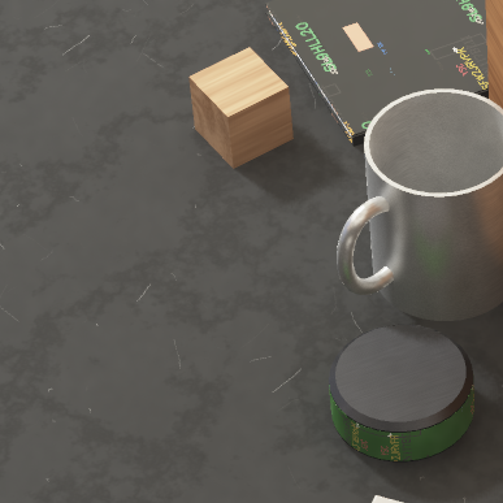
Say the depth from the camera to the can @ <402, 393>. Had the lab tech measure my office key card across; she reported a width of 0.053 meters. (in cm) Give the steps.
Physical span ≈ 8.4 cm
Opposite edges: (330, 393), (473, 393)
Span in the image = 473 - 330 = 143 px
Focal length ≈ 3710 px
Depth = focal length × physical span / span in the image = 3710 × 8.4 / 143 = 217.9 cm
